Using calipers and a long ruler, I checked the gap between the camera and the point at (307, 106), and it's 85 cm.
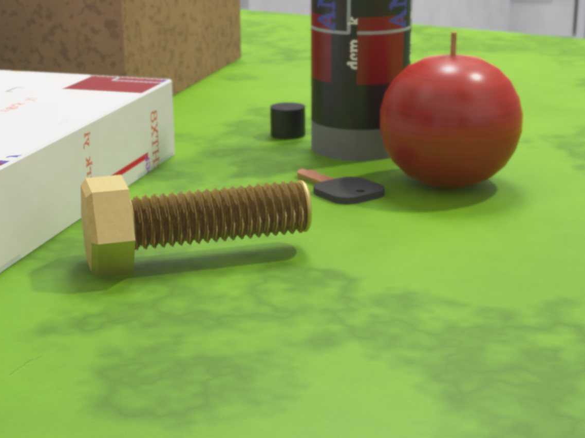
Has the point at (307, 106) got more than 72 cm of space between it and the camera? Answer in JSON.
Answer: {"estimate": true}
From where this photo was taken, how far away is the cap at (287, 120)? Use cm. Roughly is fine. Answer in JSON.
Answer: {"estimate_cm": 75}
